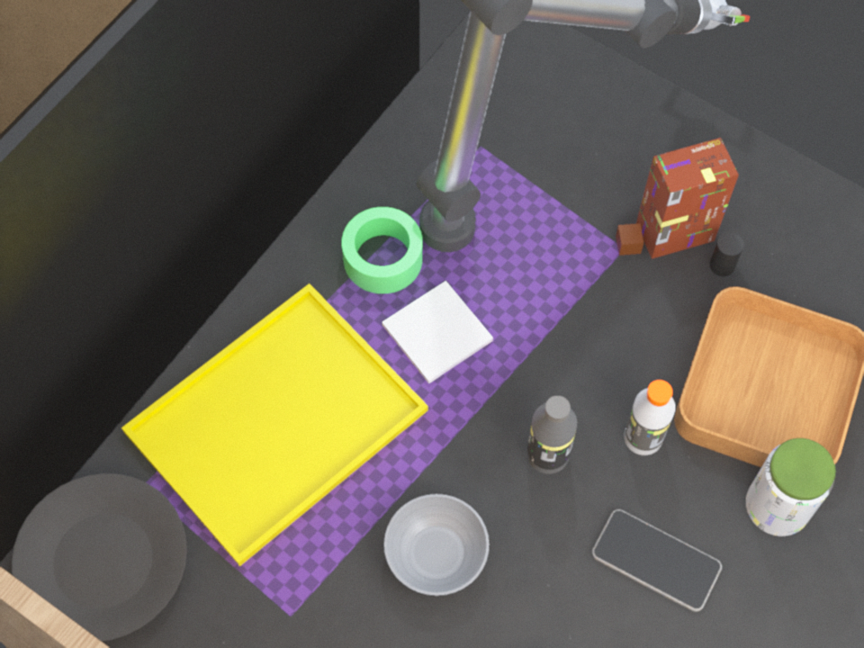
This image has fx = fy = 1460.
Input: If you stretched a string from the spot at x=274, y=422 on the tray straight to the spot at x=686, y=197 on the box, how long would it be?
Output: 0.61 m
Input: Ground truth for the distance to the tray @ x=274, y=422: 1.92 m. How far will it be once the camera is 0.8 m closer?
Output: 1.12 m
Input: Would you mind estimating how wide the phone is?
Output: 0.07 m
